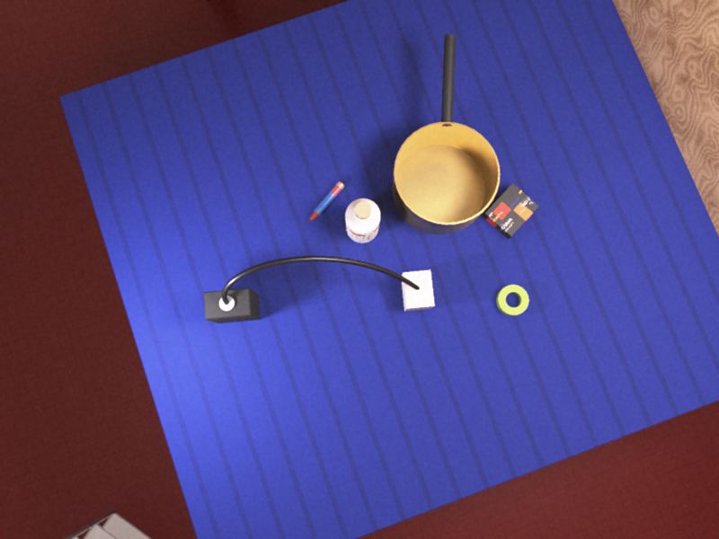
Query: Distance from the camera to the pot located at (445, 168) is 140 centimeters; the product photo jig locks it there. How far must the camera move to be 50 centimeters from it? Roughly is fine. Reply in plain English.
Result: Going by the figure you gave, it's 90 centimeters.
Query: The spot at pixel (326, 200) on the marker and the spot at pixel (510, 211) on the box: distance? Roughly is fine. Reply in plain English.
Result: It comes to 38 centimeters.
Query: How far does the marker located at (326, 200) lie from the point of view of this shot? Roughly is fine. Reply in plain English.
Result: 138 centimeters from the camera.
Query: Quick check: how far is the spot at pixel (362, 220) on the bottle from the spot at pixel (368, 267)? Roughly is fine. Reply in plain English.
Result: I get 9 centimeters.
